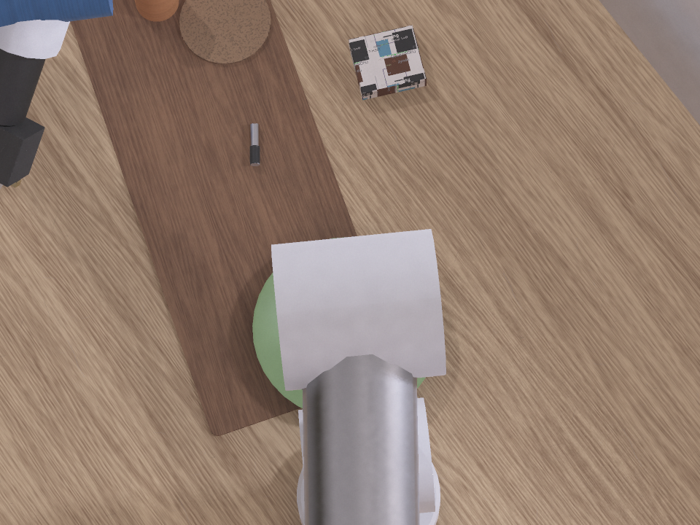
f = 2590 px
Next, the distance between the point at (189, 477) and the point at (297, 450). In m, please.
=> 0.11m.
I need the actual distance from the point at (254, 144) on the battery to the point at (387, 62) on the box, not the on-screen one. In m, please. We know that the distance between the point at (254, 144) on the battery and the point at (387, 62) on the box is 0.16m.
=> 0.16m.
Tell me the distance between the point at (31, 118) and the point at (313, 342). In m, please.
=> 0.93m.
